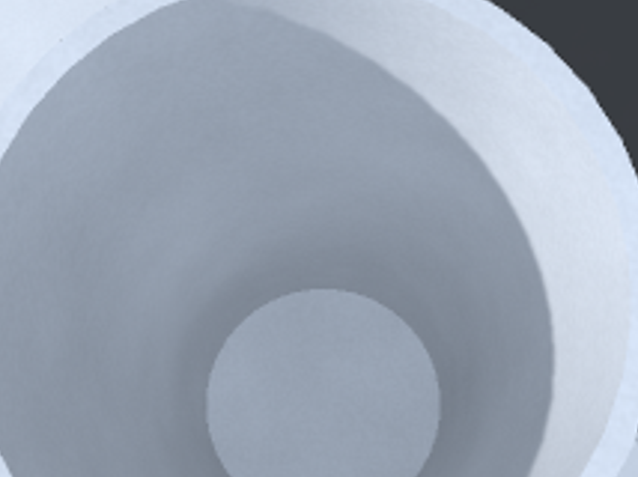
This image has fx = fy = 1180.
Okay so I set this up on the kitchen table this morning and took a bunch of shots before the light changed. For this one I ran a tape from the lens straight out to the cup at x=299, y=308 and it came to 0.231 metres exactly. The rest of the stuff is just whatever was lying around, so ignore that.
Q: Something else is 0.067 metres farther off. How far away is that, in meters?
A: 0.298
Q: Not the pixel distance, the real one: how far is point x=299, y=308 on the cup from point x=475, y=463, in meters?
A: 0.068
